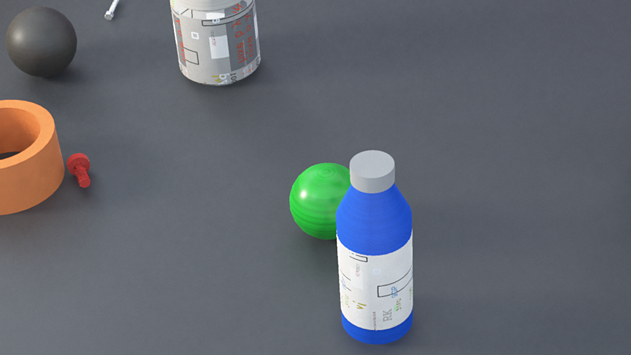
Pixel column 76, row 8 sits 130.8 cm from the camera.
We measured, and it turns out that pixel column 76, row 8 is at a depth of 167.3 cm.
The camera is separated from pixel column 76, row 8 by 167.3 cm.
